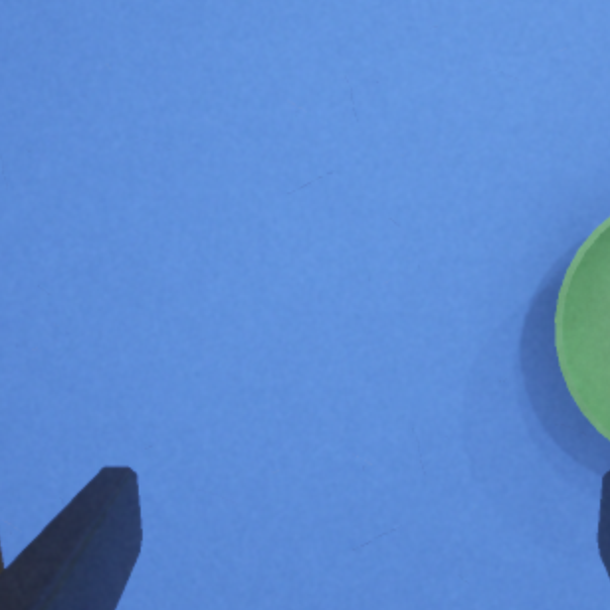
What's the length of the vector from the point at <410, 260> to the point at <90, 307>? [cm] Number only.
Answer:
14.7
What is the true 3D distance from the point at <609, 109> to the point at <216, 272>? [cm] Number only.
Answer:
19.1
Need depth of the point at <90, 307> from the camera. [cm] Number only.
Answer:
35.9
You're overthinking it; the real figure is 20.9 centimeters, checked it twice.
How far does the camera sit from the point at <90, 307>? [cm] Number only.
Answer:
20.9
